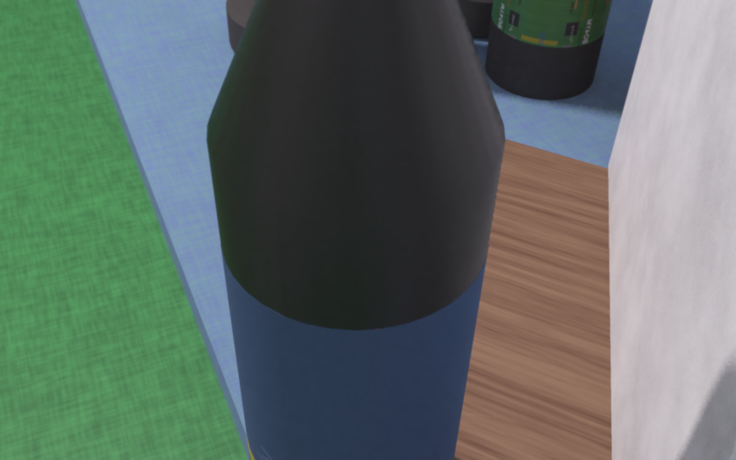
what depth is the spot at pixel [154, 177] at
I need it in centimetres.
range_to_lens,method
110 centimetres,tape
110
